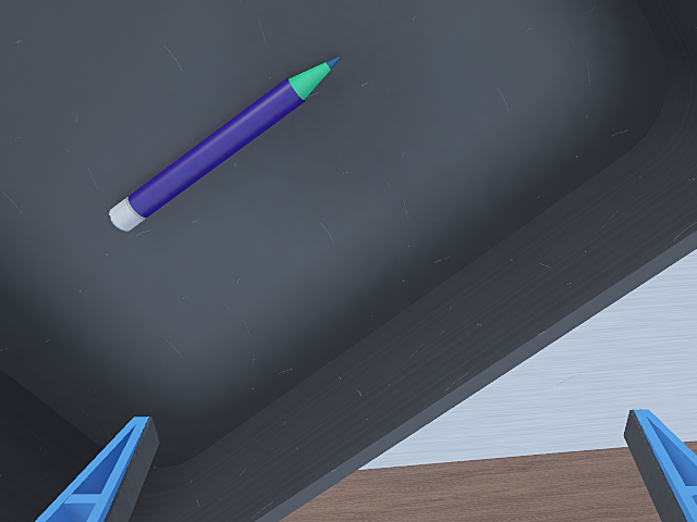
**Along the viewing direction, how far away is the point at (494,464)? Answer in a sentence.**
The camera depth at the point at (494,464) is 140 centimeters.

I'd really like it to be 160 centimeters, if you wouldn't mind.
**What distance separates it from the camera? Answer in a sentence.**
The camera sees the point at (494,464) at a depth of 140 centimeters.

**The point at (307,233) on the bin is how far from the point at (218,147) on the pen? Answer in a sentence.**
In the real scene, the point at (218,147) on the pen and the point at (307,233) on the bin are separated by 4.4 centimeters, point to point.

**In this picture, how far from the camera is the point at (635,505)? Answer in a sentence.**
The z-distance from the camera to the point at (635,505) is 146.5 centimeters.

